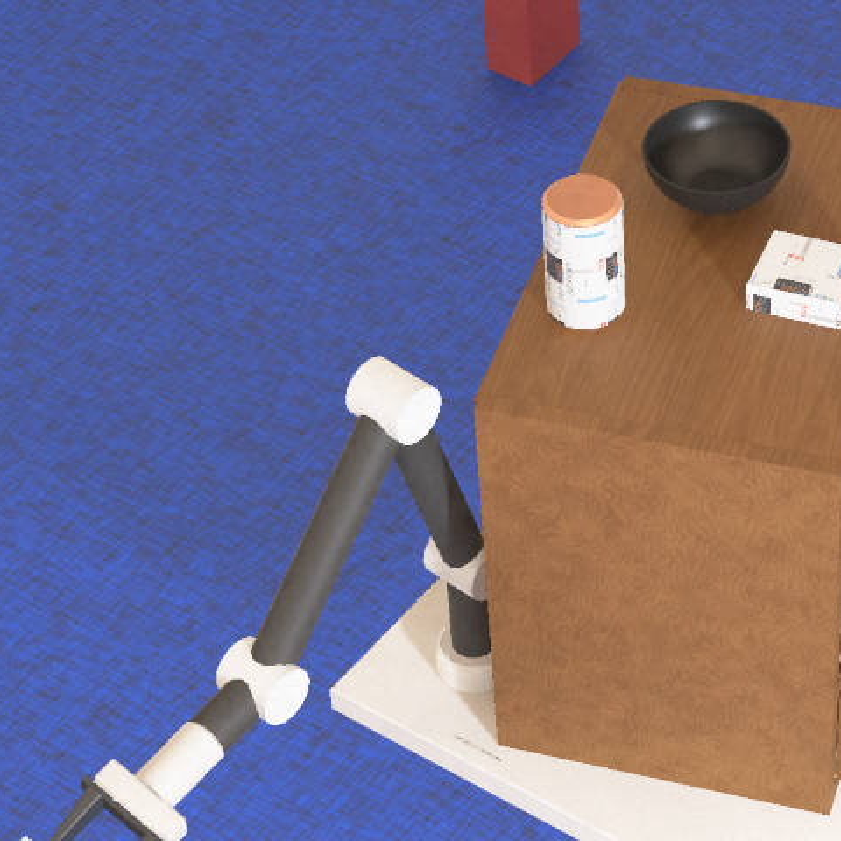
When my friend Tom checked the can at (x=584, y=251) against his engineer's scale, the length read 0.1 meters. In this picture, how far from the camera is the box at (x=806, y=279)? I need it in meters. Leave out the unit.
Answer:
2.12
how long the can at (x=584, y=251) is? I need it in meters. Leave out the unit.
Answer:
0.1
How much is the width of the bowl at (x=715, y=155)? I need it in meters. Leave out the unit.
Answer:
0.1
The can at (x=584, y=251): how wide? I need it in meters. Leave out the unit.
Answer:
0.05
